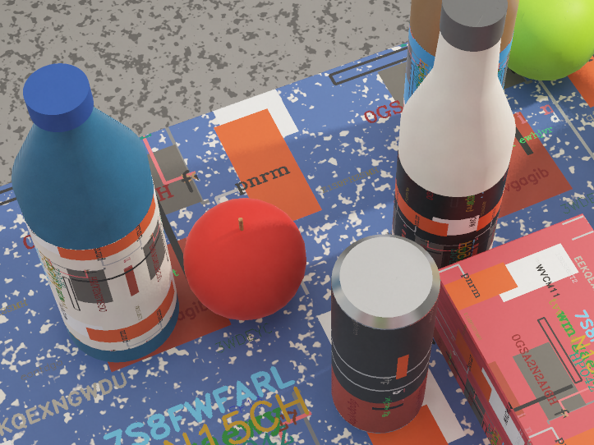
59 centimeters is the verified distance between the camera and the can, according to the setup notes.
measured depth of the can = 59 centimeters
